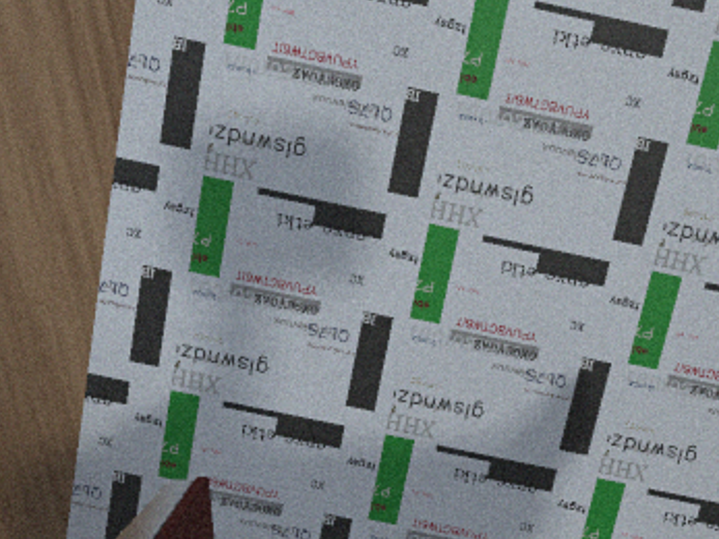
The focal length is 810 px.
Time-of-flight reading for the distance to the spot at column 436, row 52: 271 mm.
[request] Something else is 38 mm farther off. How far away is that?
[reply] 309 mm
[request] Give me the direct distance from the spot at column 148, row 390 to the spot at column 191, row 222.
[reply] 66 mm
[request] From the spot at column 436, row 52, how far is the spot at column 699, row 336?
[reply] 137 mm
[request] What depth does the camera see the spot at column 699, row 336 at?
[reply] 278 mm
